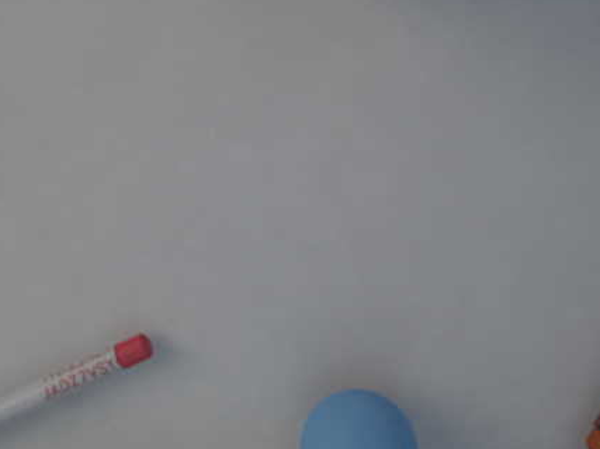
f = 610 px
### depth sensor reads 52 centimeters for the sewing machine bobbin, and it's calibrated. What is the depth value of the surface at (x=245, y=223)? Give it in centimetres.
In camera coordinates, the surface at (x=245, y=223) has a depth of 23.3 cm.

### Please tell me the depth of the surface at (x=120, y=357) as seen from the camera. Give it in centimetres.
The surface at (x=120, y=357) has a depth from the camera of 22.6 cm.

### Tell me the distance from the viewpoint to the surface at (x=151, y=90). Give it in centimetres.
Seen from the camera, the surface at (x=151, y=90) lies at a depth of 22.1 cm.

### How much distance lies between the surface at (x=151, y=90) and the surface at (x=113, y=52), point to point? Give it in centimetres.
From the surface at (x=151, y=90) to the surface at (x=113, y=52) it is 1.9 cm.

